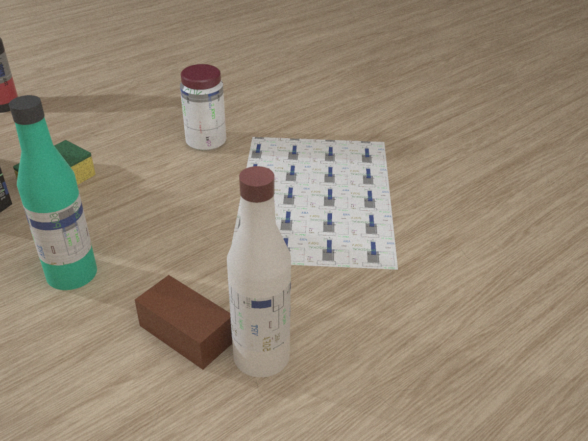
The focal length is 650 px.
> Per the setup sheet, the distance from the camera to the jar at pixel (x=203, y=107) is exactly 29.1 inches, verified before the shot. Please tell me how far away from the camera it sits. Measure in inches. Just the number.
29.1
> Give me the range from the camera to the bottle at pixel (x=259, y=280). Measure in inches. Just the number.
17.8
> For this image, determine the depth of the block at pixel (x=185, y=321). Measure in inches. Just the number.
20.6
